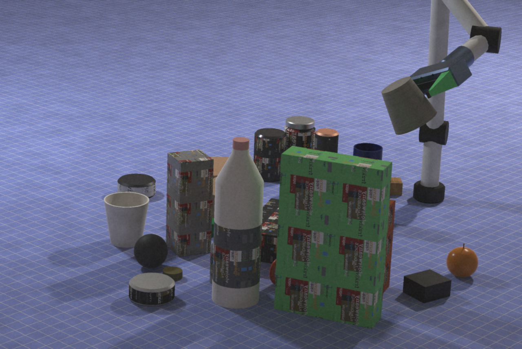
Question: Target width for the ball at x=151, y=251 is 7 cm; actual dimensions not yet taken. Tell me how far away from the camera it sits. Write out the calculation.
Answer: Physical span ≈ 6.5 cm
Endpoints: (133, 250), (167, 250)
Span in pixels = 167 - 133 = 34 px
Focal length ≈ 1440 px
Distance from the camera = focal length · physical span / span in pixels = 1440 · 6.5 / 34 = 275.3 cm
